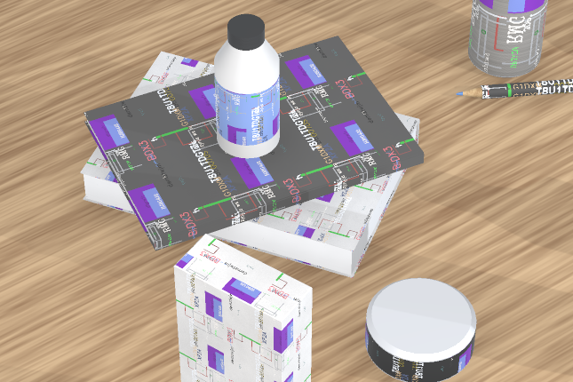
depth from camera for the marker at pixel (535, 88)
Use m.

1.64 meters

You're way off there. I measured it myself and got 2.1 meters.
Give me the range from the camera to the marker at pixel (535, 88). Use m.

2.1 meters

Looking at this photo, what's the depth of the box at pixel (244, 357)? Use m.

1.63 meters

